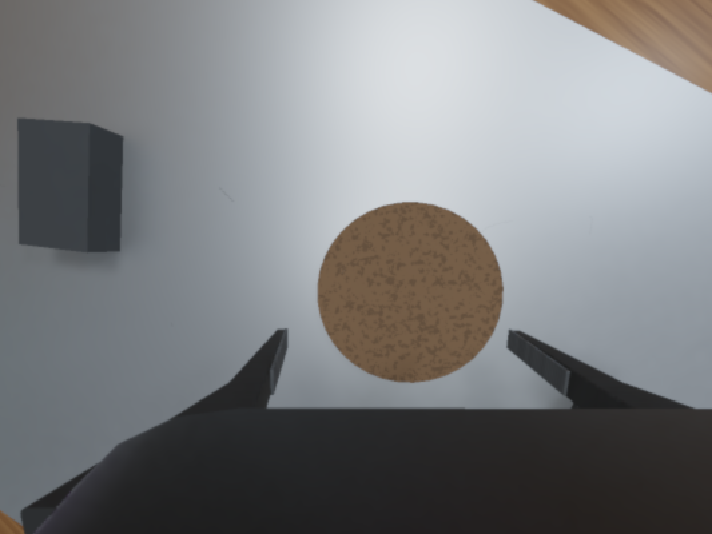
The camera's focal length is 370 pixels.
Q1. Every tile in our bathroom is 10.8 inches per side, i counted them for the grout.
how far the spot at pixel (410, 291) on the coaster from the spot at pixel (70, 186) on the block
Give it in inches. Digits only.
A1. 7.6

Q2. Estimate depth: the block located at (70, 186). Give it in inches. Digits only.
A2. 7.6

